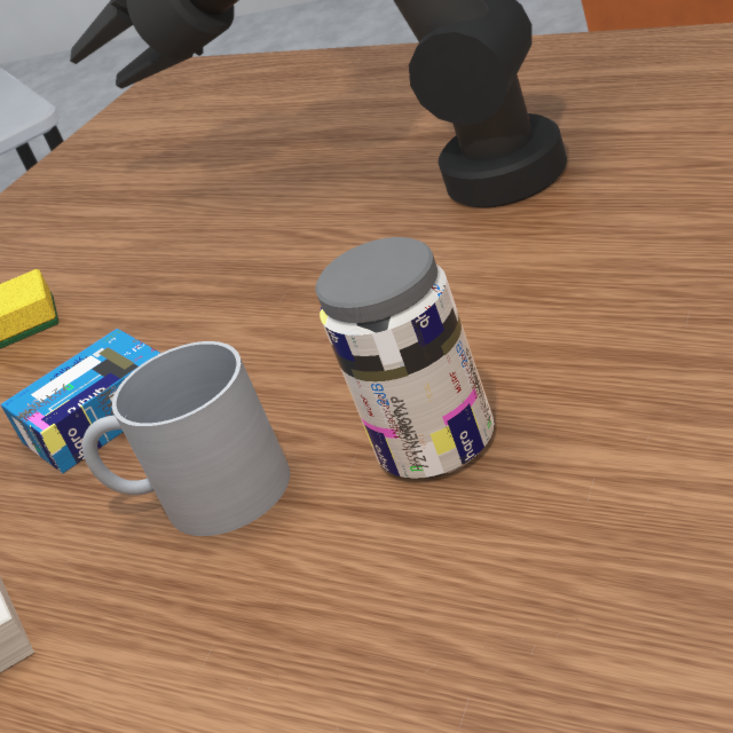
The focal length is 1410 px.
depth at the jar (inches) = 34
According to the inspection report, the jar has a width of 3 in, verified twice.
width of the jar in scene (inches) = 3
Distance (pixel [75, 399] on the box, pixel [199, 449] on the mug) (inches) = 7
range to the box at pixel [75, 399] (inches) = 40
